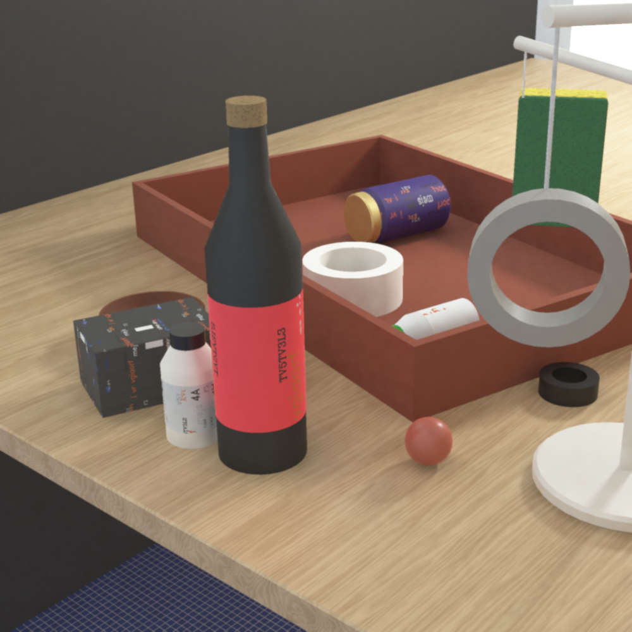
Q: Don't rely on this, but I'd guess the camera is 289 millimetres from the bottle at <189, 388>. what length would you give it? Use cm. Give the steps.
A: Depth ≈ 90.3 cm
Opposite edges: (183, 322), (192, 448)
Size in the image = √((192 - 183)² + (448 - 322)²) = 126 px
Focal length ≈ 1060 px
Real size = depth × size in the image / focal length = 90.3 × 126 / 1060 = 10.7 cm
